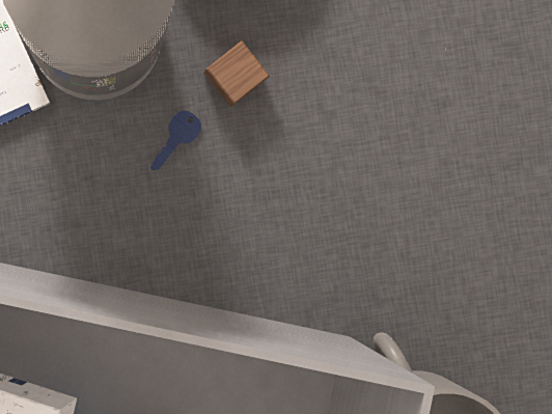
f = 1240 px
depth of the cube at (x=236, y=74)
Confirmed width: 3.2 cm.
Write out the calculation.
Physical size: about 3.2 cm (given)
Endpoints: (217, 89), (256, 58)
Size in pixels = sqrt((256 - 217)^2 + (89 - 58)^2) = 50 px
Depth = focal length * physical size / size in pixels = 1240 * 3.2 / 50 = 79.4 cm
